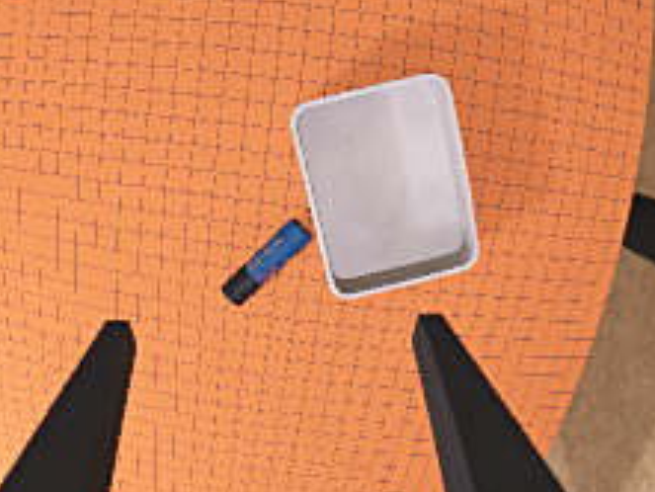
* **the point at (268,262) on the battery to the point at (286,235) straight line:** 20 mm.
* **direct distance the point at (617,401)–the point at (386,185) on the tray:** 575 mm.
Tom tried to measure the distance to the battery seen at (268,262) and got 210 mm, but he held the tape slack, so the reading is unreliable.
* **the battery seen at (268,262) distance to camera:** 303 mm.
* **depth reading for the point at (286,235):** 300 mm.
